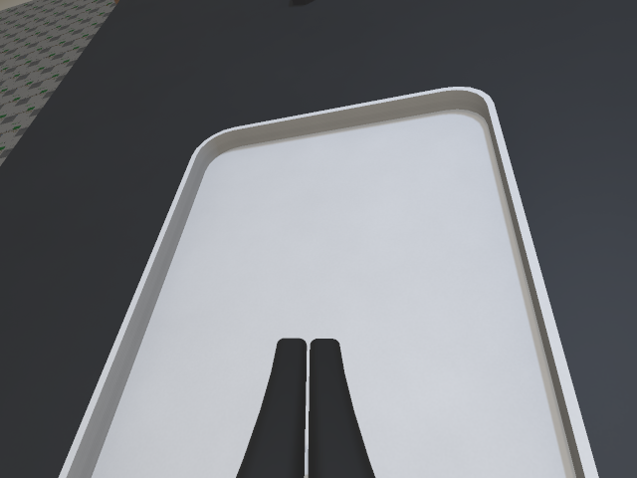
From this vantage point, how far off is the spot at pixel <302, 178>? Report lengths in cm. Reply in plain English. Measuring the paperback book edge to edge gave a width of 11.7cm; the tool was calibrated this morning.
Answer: Depth: 21.1 centimeters.
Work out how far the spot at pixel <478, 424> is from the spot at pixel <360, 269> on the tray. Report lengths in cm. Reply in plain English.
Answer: Close to 6.3 centimeters.
